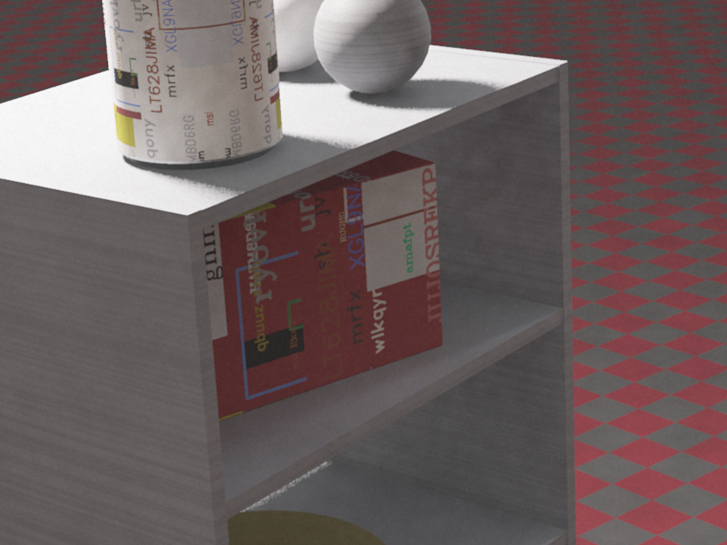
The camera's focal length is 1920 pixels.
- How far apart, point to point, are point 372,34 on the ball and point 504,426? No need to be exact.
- approx 26 cm
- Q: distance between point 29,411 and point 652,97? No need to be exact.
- About 222 cm, straight-line.
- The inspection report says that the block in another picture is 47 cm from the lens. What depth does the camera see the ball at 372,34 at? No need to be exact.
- 90 cm, roughly.
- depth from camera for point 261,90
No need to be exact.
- Estimated at 83 cm.
